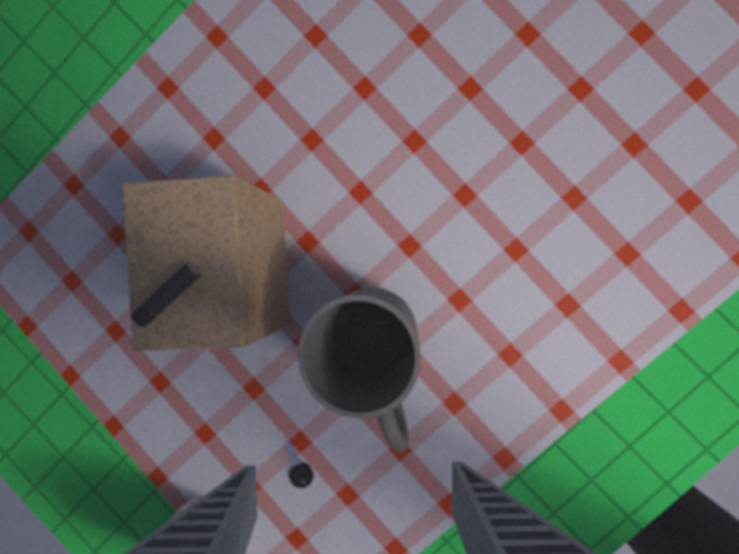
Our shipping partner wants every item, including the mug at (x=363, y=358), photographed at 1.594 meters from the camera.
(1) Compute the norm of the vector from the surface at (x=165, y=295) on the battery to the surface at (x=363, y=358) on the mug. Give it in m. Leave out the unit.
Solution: 0.154
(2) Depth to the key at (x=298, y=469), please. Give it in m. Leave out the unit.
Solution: 0.344
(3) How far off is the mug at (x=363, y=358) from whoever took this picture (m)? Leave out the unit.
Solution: 0.338
